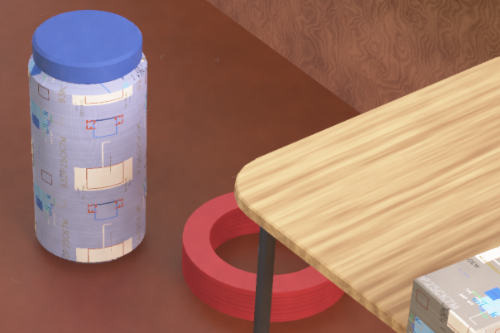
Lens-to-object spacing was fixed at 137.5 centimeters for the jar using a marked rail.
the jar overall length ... 22.3 centimeters
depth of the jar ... 137.5 centimeters
